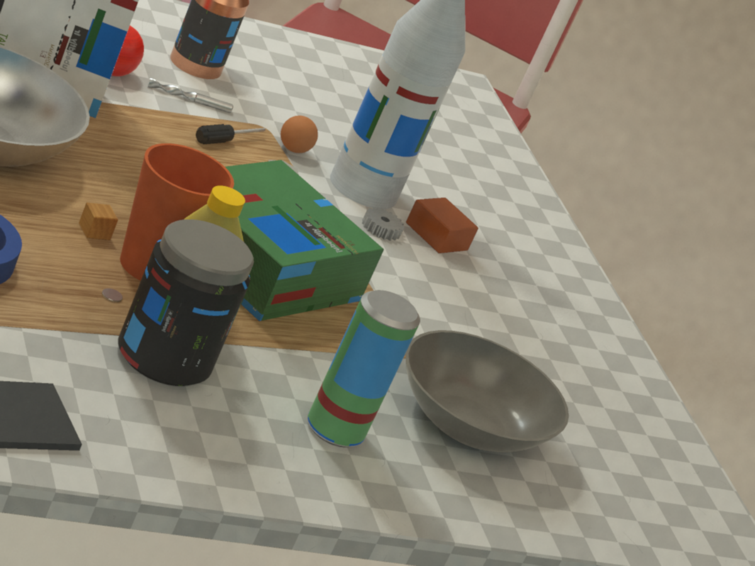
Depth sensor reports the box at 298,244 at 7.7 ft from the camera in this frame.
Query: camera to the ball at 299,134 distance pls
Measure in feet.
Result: 8.8
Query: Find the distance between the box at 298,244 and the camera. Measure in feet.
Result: 7.7
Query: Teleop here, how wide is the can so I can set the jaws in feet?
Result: 0.2
